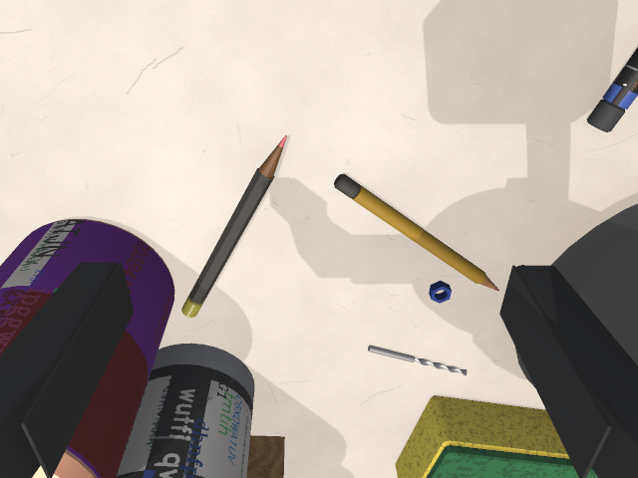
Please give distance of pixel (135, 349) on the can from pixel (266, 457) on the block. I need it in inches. 5.9 inches
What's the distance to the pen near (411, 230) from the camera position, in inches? 8.6 inches
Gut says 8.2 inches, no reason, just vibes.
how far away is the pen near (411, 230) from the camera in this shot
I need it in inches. 8.6 inches
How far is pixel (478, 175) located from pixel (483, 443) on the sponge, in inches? 6 inches
